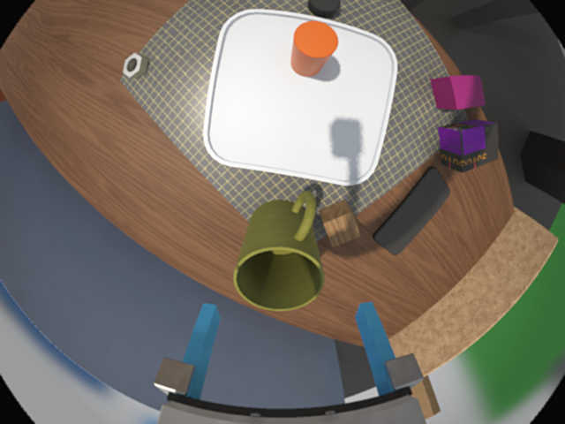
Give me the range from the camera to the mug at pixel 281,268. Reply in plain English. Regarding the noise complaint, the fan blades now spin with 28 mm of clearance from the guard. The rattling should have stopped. About 274 mm.
